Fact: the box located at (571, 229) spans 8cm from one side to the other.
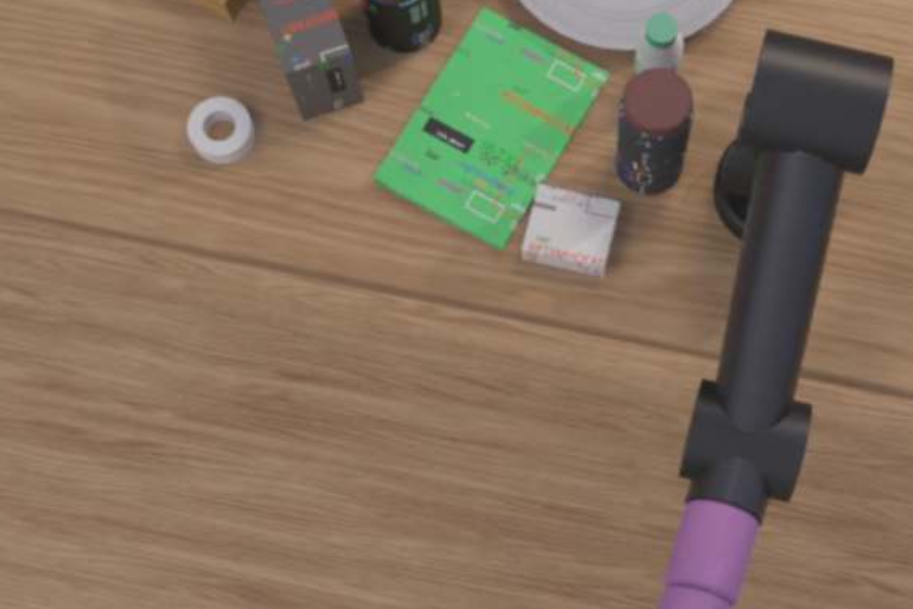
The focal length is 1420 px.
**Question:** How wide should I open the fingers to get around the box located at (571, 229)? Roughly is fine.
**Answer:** 8cm.

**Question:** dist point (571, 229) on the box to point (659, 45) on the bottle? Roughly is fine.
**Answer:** 19cm.

